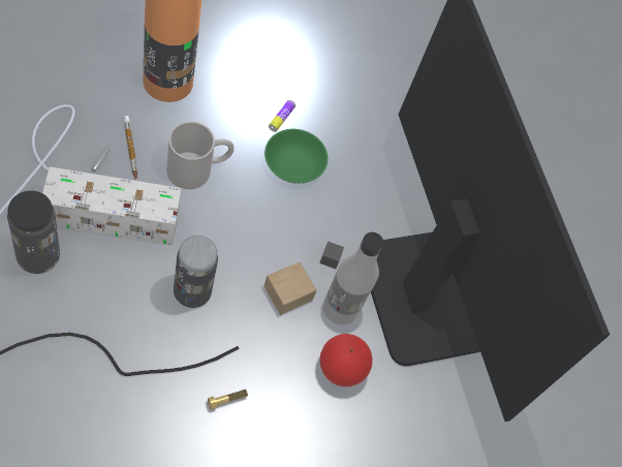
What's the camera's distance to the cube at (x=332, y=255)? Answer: about 158 cm
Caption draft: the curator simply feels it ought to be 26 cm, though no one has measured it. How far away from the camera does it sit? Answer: about 158 cm
